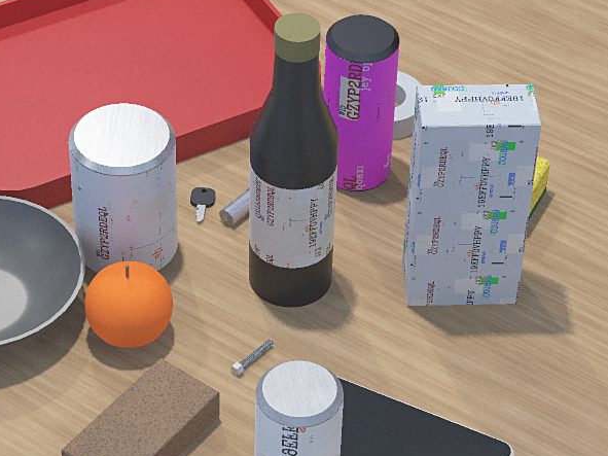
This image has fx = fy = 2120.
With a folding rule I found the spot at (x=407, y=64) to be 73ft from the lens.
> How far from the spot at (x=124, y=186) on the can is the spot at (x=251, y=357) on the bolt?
roughly 0.5ft
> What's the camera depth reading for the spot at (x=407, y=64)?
73ft can't be right. It looks like about 5.6ft.
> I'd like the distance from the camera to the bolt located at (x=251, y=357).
roughly 4.8ft
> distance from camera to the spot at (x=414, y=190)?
roughly 4.7ft
